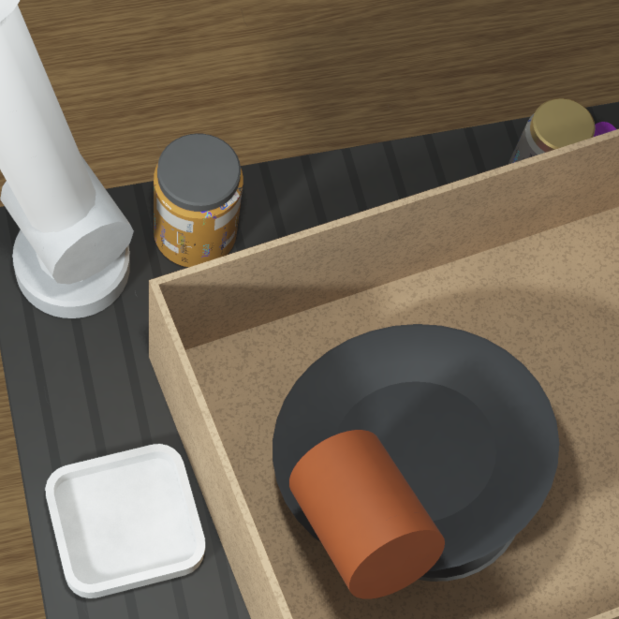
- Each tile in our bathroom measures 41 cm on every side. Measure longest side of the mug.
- ~13.2 cm
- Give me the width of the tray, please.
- ~13.2 cm
